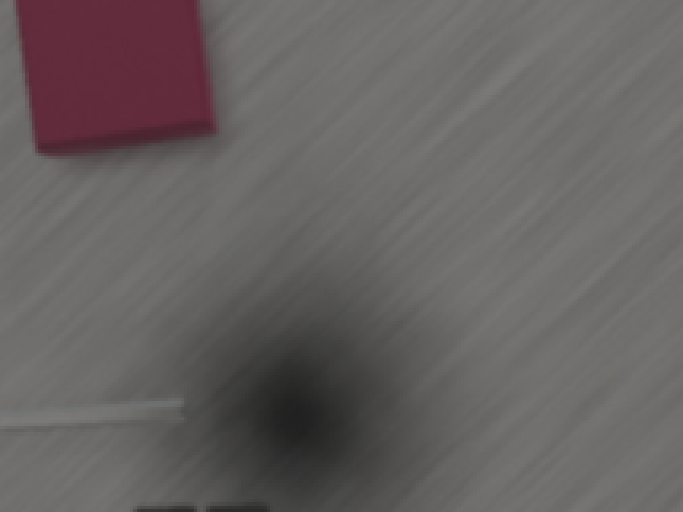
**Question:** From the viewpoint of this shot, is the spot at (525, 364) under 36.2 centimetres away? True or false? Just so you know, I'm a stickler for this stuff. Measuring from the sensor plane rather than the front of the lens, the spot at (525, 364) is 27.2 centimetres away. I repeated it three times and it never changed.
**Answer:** true

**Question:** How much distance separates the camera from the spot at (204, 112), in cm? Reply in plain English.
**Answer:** The depth is 24.9 centimetres.

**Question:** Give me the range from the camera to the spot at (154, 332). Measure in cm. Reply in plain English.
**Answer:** The depth is 27 centimetres.

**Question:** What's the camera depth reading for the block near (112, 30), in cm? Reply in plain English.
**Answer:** It's 24.9 centimetres away.

